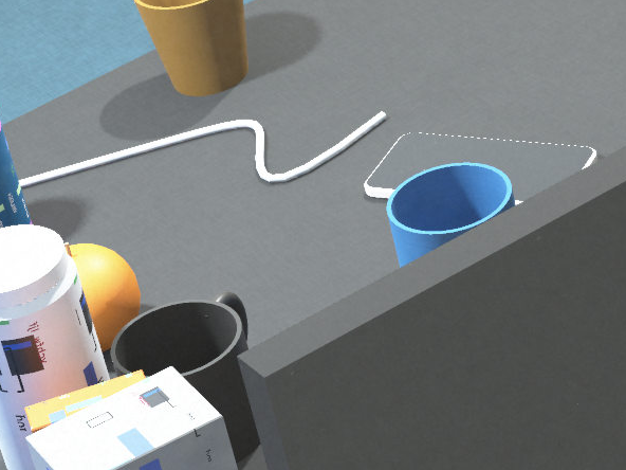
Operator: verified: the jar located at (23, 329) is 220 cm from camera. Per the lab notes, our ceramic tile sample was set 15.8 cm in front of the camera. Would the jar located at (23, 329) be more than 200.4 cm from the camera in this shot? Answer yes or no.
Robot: yes
